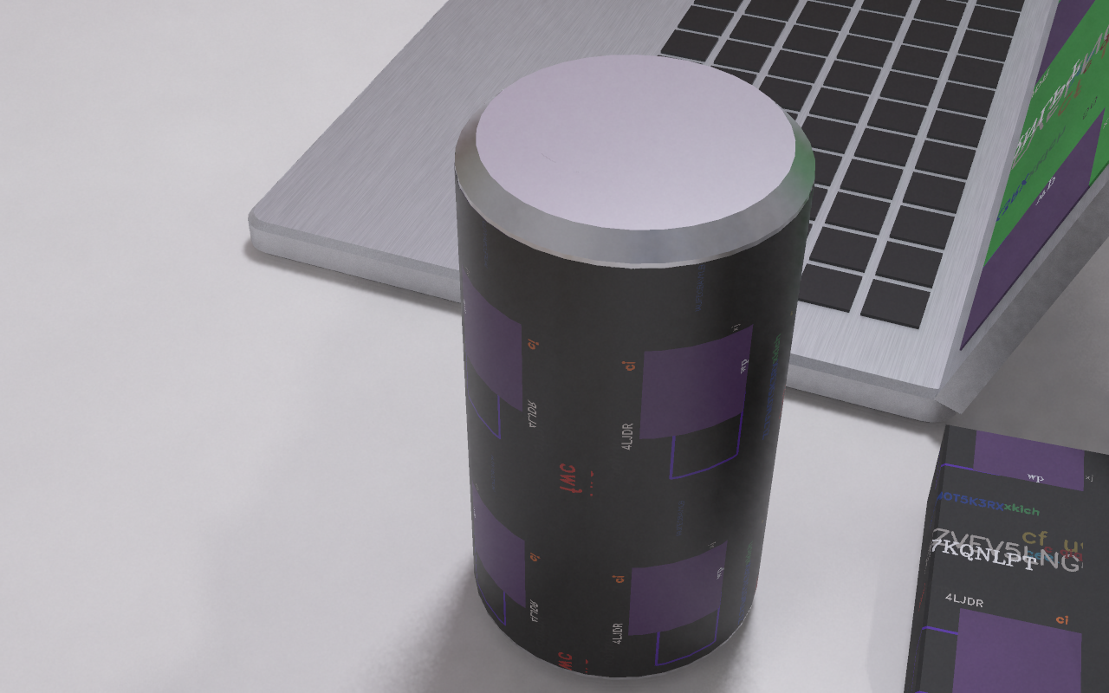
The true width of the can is 6.3 centimetres.
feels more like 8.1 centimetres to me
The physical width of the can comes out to 6.3 centimetres.
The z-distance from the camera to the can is 26 centimetres.
